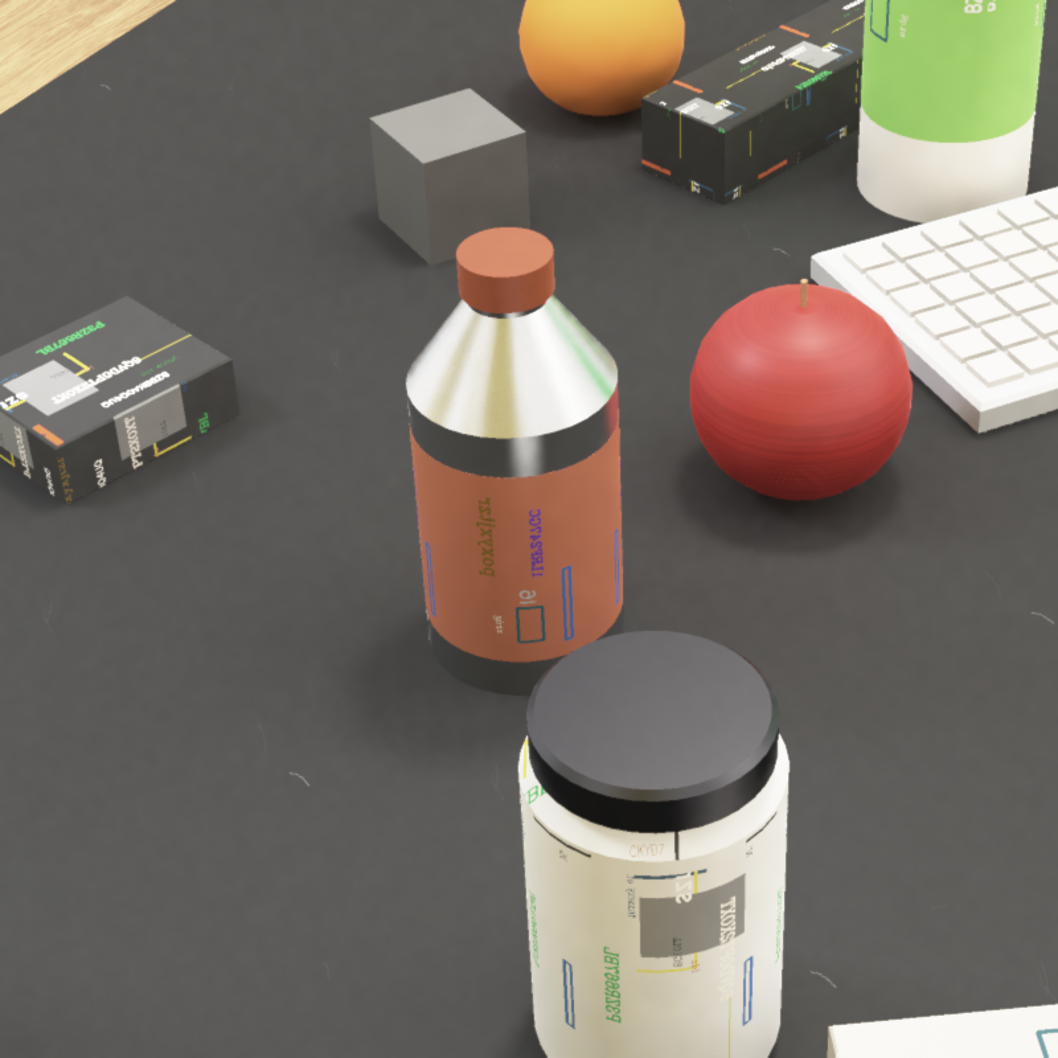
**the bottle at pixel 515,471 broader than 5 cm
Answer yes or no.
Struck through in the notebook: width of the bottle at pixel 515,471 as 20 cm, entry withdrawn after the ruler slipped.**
Yes.

